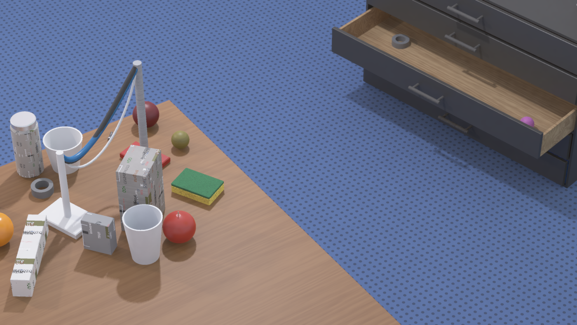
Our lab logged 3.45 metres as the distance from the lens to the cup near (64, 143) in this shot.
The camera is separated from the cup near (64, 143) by 3.45 metres.
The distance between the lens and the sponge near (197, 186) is 3.35 metres.
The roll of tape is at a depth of 3.34 metres.
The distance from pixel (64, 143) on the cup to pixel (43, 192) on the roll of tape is 0.16 metres.
